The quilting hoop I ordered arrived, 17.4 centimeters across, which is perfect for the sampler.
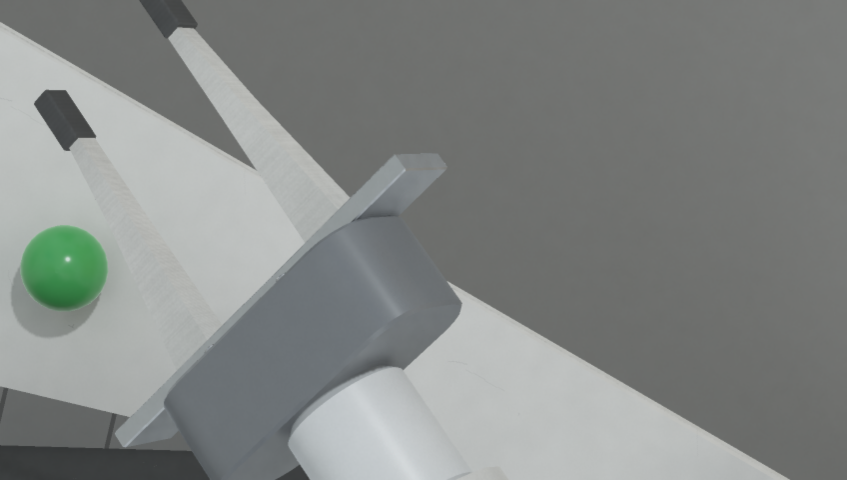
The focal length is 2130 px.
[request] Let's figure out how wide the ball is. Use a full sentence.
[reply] The width of the ball is 3.9 centimeters.
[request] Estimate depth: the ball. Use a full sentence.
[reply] Relative to the camera, the ball sits at a depth of 96 centimeters.
